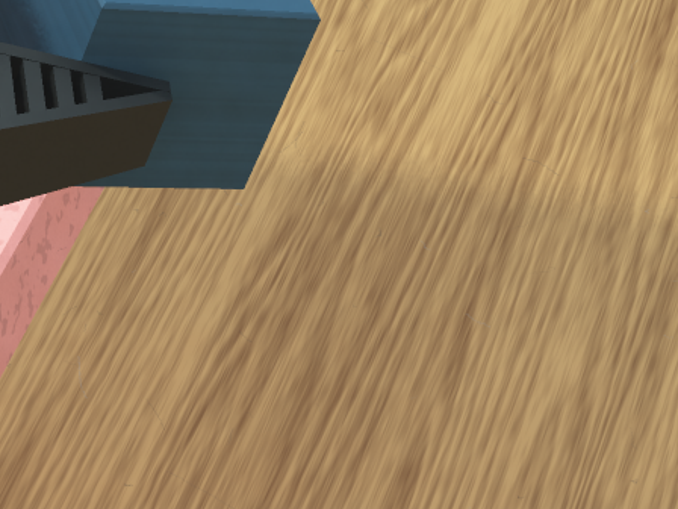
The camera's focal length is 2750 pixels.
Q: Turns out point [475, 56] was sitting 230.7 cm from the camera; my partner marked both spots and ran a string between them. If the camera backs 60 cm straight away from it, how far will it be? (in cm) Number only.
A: 290.7
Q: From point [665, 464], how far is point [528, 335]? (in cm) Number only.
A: 16.3
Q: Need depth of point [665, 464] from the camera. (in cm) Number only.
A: 197.3
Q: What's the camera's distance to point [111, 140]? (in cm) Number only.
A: 52.6
